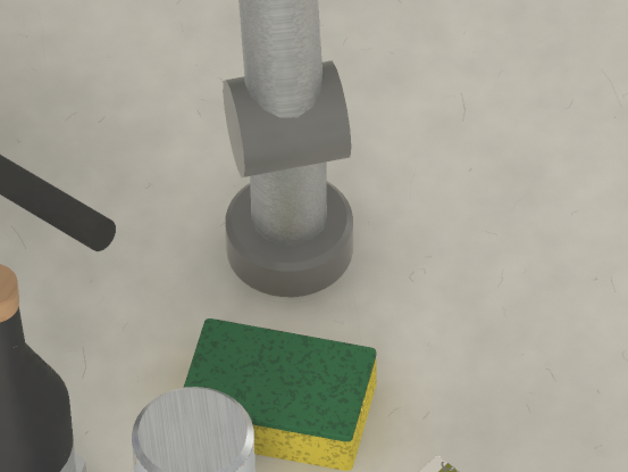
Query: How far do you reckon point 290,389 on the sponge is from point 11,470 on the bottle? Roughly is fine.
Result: 0.3 meters
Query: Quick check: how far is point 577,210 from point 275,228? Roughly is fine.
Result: 0.2 meters
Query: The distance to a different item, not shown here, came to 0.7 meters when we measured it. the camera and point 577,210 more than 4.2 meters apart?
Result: nope
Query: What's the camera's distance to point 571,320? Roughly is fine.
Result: 2.8 meters
